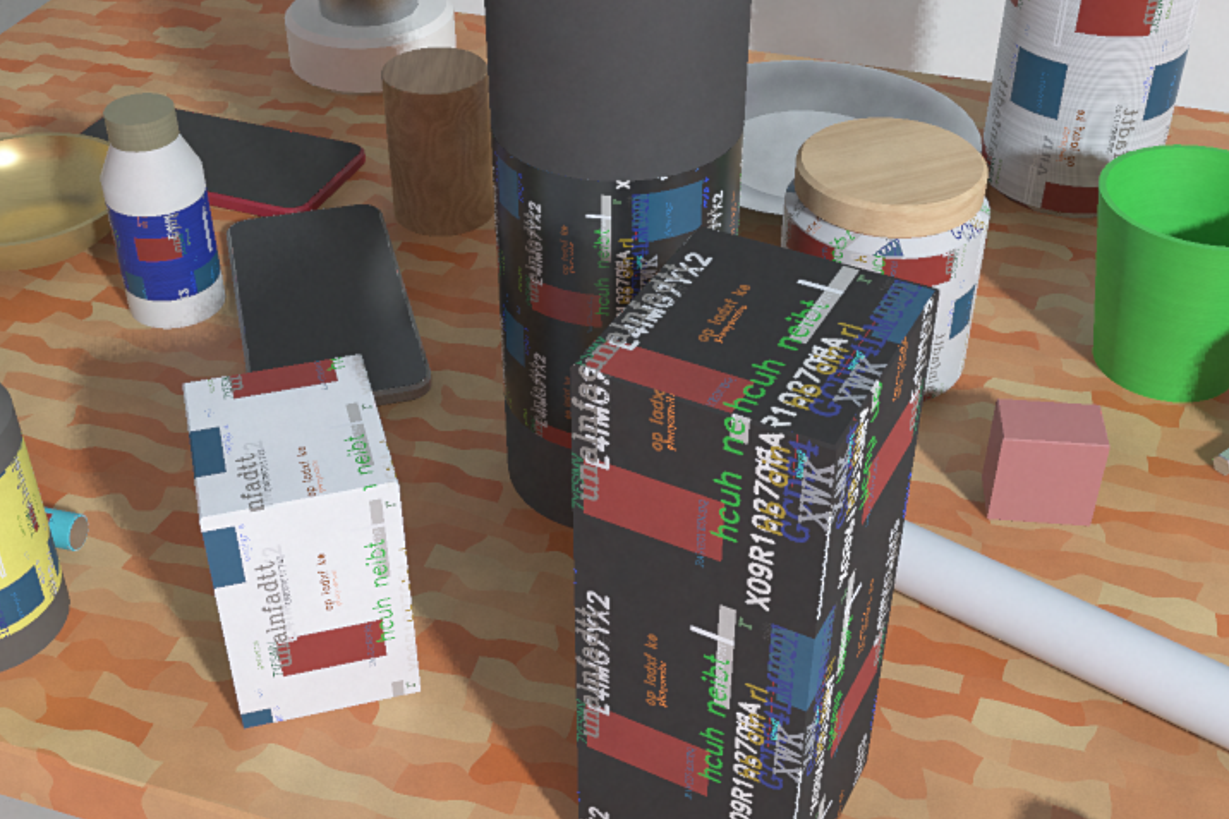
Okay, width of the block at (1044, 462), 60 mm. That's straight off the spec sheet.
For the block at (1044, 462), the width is 60 mm.
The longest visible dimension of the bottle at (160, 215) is 145 mm.
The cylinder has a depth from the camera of 1028 mm.
